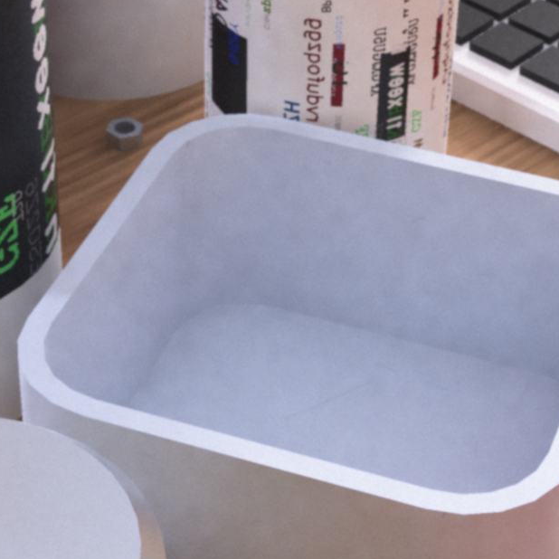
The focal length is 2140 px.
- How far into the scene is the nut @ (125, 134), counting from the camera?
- 621 millimeters or so.
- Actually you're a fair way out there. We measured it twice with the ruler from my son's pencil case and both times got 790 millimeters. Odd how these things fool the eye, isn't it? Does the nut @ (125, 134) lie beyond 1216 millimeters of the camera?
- no
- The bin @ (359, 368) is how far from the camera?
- The camera is 694 millimeters from the bin @ (359, 368).
